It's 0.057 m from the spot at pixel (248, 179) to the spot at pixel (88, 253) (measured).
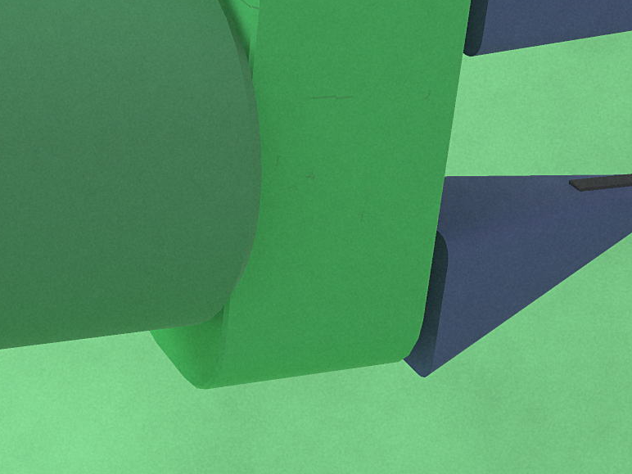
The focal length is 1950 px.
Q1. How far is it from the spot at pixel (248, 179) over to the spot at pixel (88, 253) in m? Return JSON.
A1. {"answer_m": 0.057}

